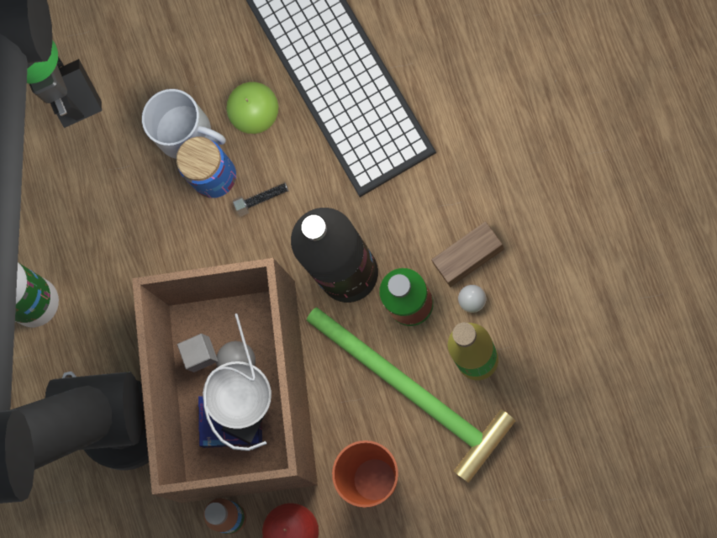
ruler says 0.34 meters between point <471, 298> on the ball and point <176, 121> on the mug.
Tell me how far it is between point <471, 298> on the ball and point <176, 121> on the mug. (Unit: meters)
0.34
